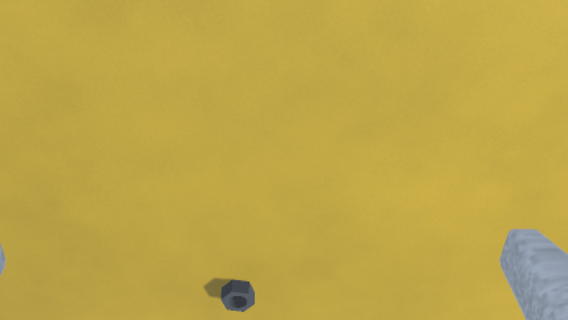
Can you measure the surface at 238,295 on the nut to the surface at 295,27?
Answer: 12.6 centimeters
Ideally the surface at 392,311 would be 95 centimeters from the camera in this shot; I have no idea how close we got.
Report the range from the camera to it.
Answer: 30.1 centimeters
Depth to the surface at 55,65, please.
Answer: 21.2 centimeters
